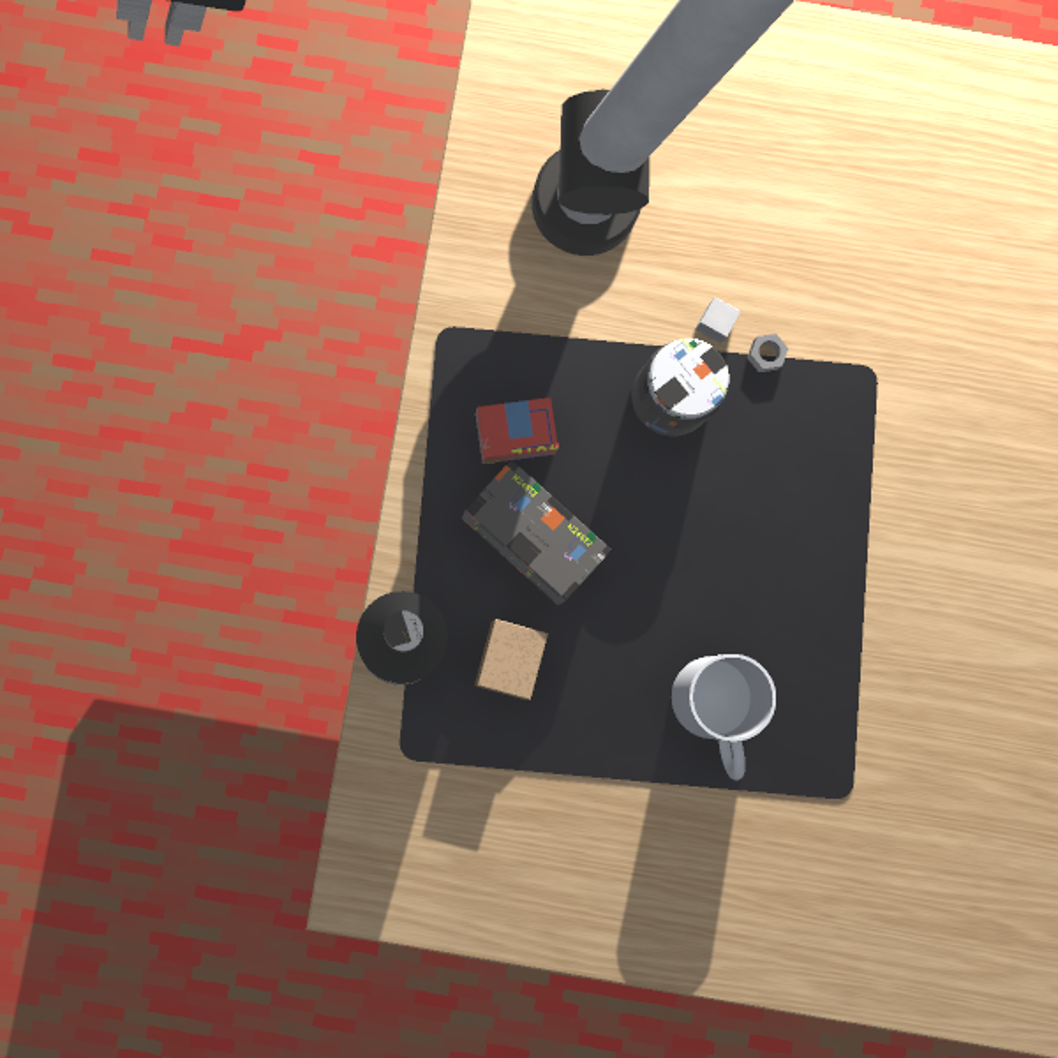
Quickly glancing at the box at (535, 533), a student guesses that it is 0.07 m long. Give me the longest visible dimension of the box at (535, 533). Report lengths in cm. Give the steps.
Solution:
Depth ≈ 142.9 cm
Edge pixels: (485, 487), (584, 577)
Span in the image = sqrt((584 - 485)^2 + (577 - 487)^2) = 134 px
Focal length ≈ 1580 px
True span = depth * span in the image / focal length = 142.9 * 134 / 1580 = 12.1 cm
